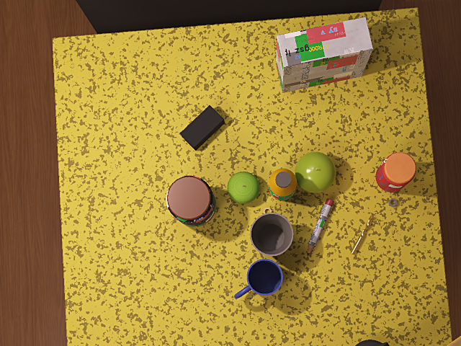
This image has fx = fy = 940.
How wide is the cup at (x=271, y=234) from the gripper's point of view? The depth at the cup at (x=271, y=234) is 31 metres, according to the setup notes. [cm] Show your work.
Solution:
31 metres can't be right, so I'll go by the picture.
Distance ≈ 182.7 cm
Edge pixels: (250, 234), (292, 234)
Span in the image = 292 - 250 = 42 px
Real span = distance * span in the image / focal length = 182.7 * 42 / 940 = 8.2 cm
